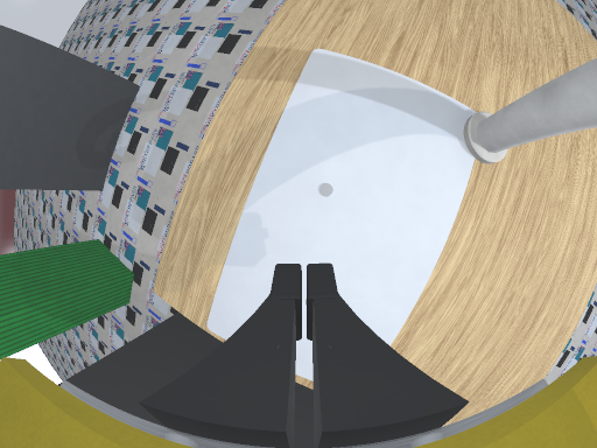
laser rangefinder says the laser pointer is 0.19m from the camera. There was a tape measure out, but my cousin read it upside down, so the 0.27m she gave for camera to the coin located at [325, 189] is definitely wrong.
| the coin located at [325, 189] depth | 0.37m |
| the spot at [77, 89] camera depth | 0.73m |
